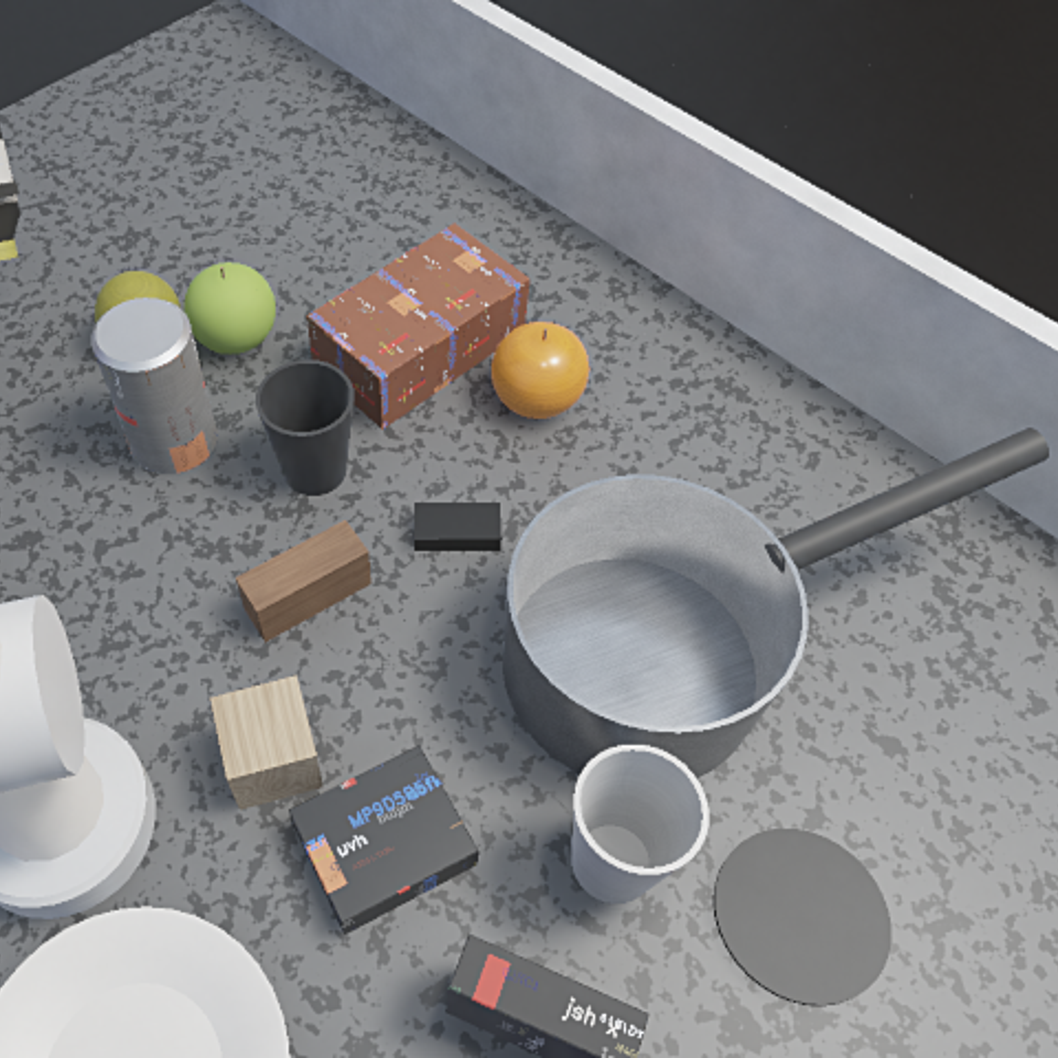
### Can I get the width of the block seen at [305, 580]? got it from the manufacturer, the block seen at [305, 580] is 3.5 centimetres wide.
3.5 centimetres

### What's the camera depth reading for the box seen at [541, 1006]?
Roughly 39.8 centimetres

